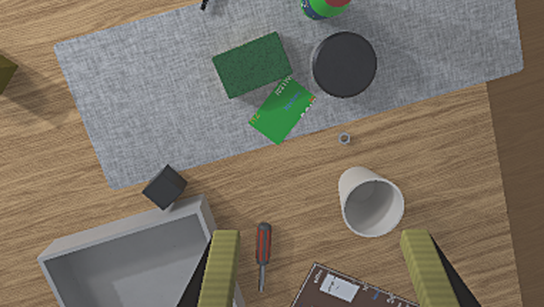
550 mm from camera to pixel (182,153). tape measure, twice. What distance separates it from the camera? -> 550 mm
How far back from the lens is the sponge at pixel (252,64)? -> about 493 mm
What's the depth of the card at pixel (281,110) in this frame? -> about 537 mm
